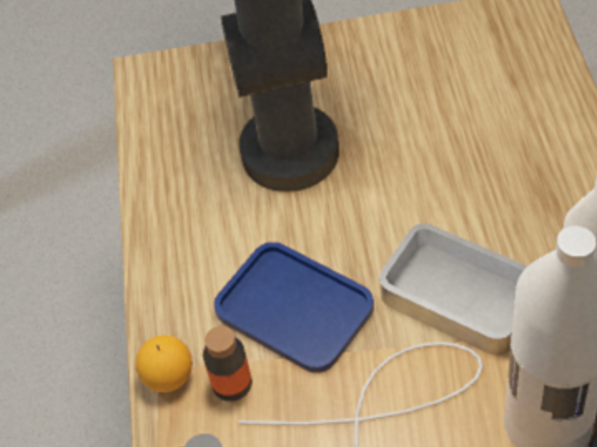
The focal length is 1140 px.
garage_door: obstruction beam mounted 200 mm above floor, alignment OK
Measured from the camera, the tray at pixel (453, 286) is 1266 mm away.
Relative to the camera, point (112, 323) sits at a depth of 2393 mm.
